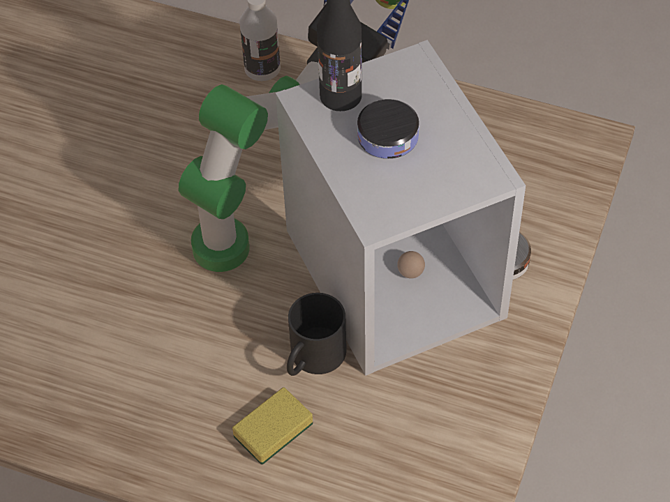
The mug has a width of 0.08 m.
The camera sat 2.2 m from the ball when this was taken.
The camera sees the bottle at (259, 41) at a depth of 2.41 m.
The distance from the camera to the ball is 2.2 m.
